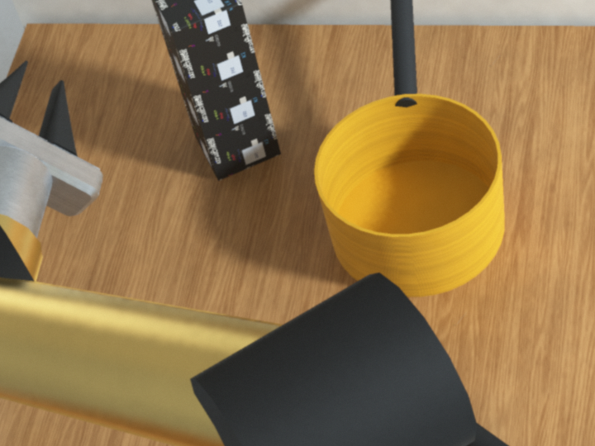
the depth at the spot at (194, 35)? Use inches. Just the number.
55.7
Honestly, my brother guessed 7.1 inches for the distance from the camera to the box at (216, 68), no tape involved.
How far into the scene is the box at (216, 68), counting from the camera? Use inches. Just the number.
57.3
